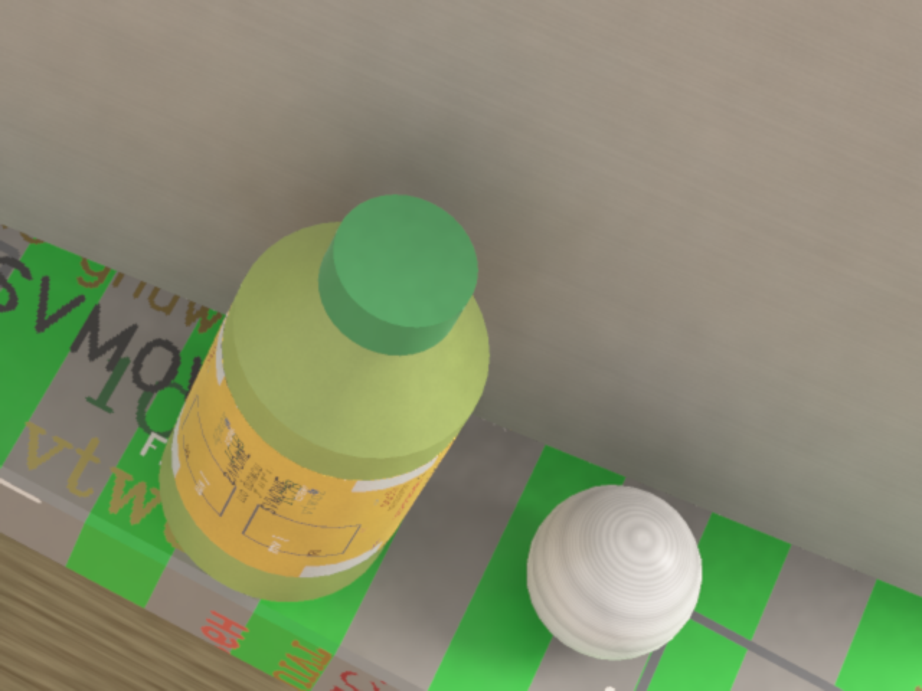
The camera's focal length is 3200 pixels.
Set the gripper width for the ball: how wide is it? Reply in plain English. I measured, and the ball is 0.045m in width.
0.045m, as you mentioned.
